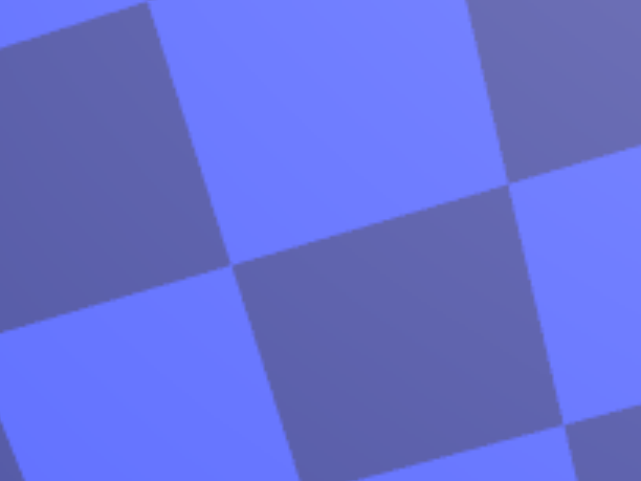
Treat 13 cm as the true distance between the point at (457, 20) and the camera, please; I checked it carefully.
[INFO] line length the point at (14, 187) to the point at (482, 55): 4 cm
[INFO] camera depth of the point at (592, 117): 13 cm
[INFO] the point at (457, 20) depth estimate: 13 cm
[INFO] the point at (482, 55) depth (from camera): 13 cm
